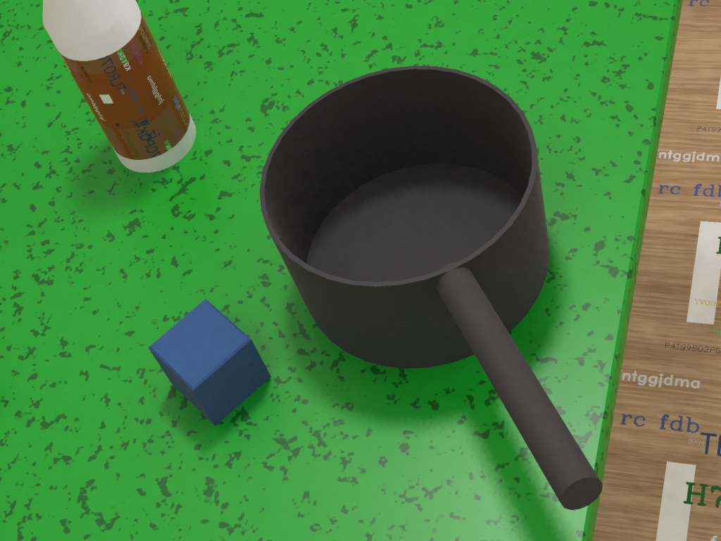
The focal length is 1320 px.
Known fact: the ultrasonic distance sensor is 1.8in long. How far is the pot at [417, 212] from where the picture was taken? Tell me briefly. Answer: Around 34.9in.
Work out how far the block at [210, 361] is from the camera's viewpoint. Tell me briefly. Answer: Roughly 31.5in.
